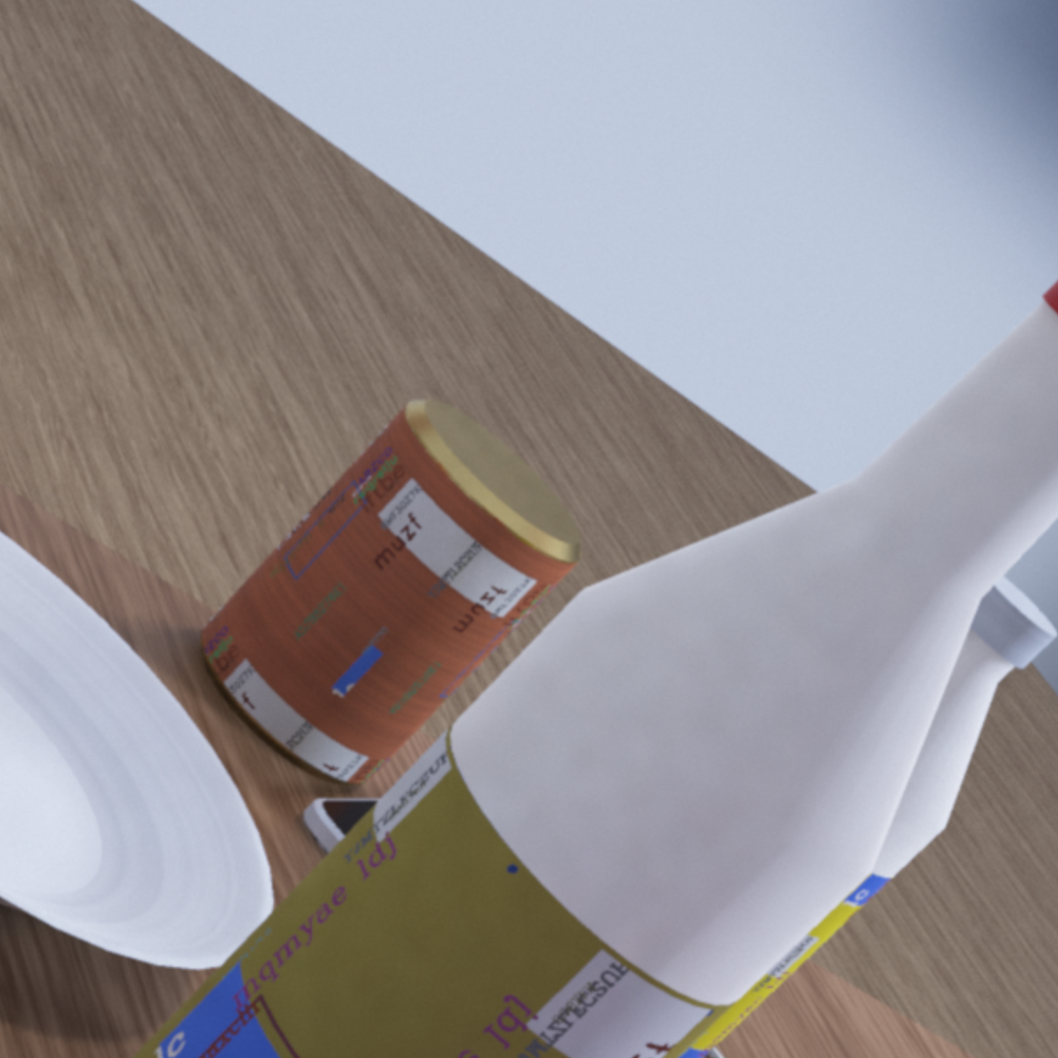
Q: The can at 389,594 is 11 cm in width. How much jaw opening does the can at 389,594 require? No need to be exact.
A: 11 cm.
